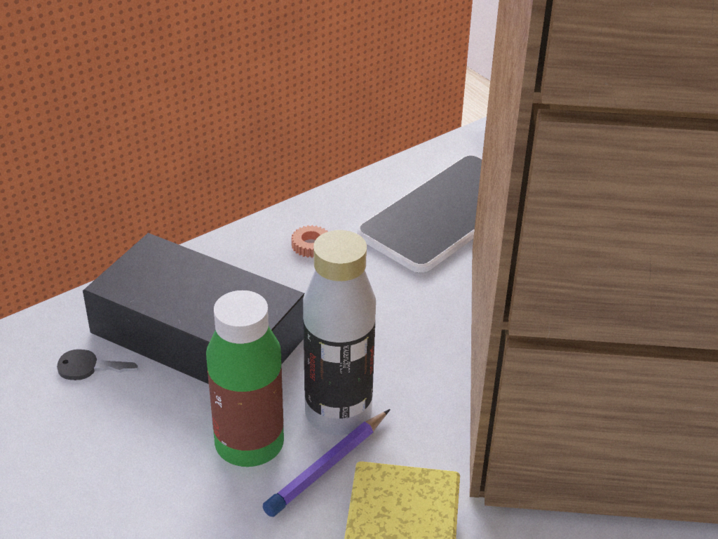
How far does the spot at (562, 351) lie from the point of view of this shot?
~0.58 m
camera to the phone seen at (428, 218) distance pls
~0.869 m
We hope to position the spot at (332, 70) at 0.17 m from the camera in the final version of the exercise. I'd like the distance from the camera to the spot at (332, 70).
~1.36 m
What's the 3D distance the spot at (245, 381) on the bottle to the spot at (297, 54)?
~0.738 m
